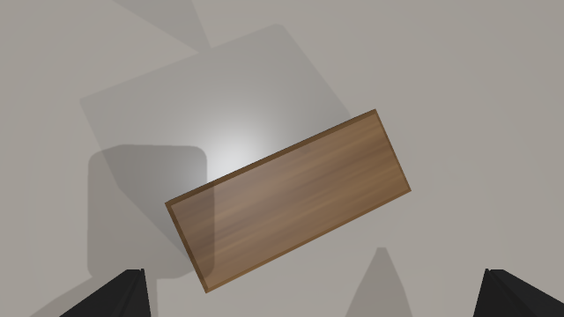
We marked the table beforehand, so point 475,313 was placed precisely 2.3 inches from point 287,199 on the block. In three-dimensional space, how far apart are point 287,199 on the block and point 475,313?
2.3 inches.
